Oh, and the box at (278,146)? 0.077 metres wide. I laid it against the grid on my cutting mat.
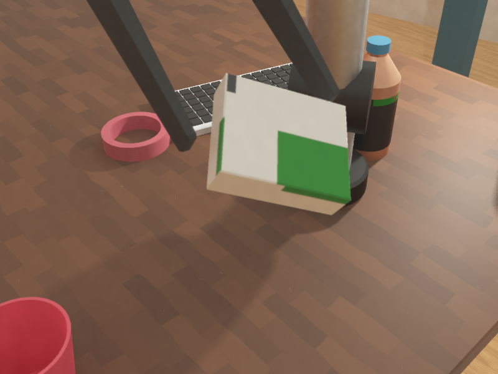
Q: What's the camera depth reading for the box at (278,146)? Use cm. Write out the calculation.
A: Physical span ≈ 7.7 cm (from the question)
Opposite edges: (211, 130), (348, 158)
Span in pixels = sqrt((348 - 211)^2 + (158 - 130)^2) = 140 px
Focal length ≈ 540 px
Depth = focal length * physical span / span in pixels = 540 * 7.7 / 140 = 29.7 cm
